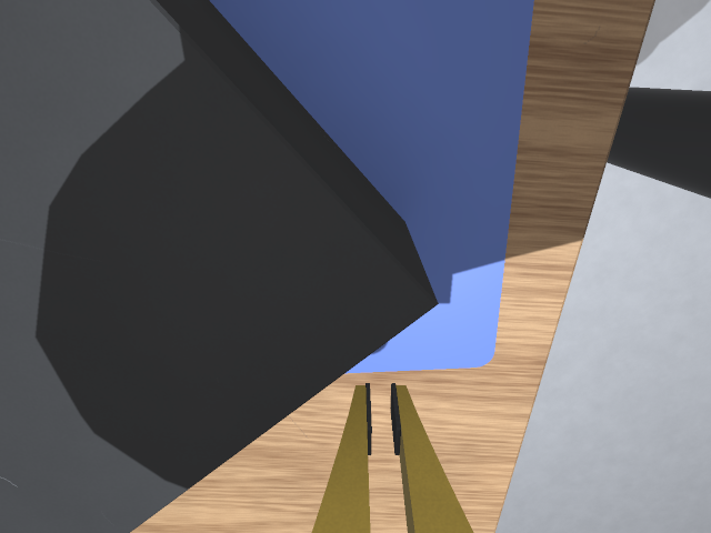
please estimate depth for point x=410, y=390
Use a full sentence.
Point x=410, y=390 is at a depth of 207 millimetres.
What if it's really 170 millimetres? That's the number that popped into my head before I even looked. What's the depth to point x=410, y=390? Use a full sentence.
The distance between the lens and point x=410, y=390 is 207 millimetres.
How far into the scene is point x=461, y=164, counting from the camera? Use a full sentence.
In camera coordinates, point x=461, y=164 has a depth of 163 millimetres.
